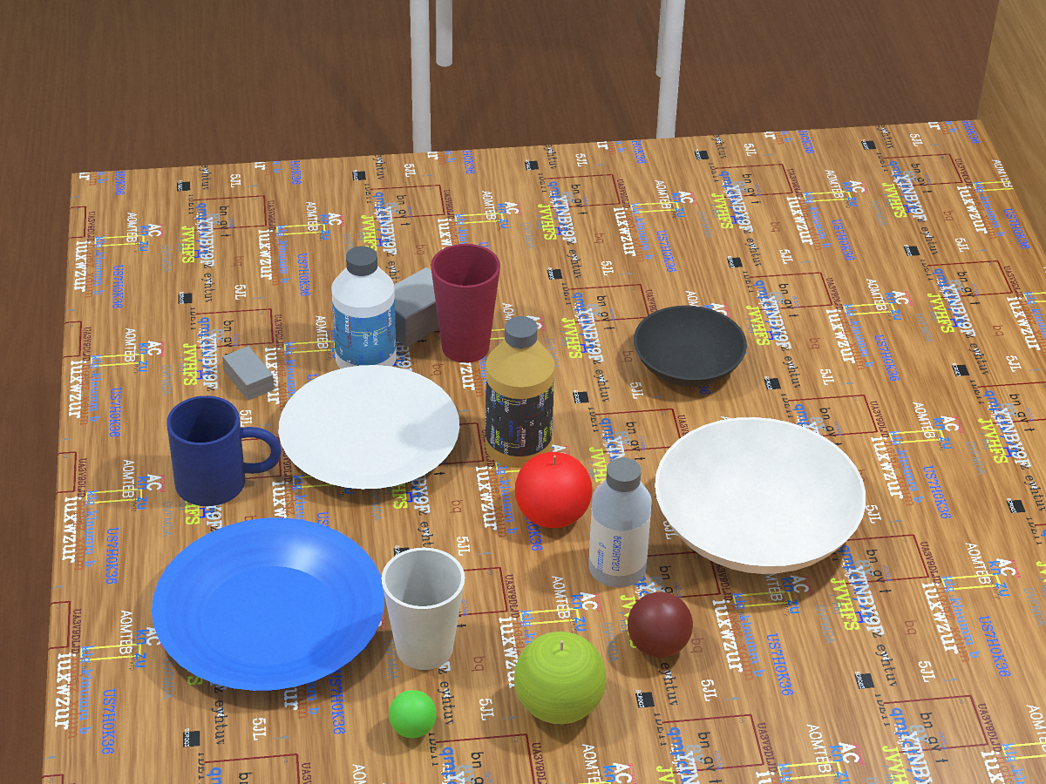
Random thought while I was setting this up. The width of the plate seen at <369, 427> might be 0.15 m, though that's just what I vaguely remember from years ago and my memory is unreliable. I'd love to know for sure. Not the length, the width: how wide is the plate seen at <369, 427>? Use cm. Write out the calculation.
Depth: about 206.9 cm
Edge pixels: (279, 426), (458, 426)
Span in the image = 458 - 279 = 179 px
Focal length: about 2170 px
True span = depth * span in the image / focal length = 206.9 * 179 / 2170 = 17.1 cm
